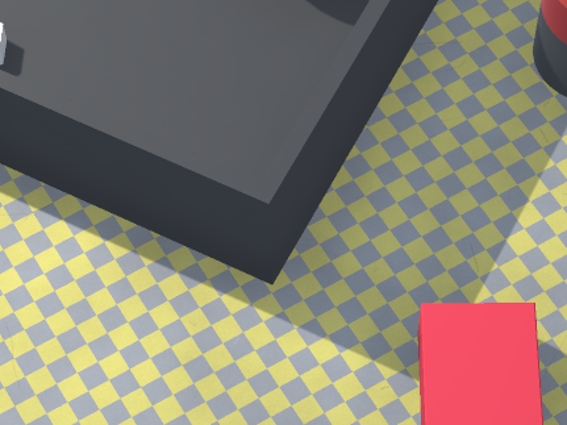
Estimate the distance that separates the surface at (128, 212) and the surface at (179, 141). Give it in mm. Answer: Approximately 49 mm.
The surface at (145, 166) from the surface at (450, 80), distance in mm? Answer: About 177 mm apart.
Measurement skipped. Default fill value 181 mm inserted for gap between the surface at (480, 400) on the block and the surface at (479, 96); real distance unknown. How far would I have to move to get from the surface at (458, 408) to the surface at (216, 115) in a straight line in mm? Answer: Estimated: 204 mm.
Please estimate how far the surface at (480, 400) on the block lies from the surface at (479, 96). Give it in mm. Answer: They're about 180 mm apart.
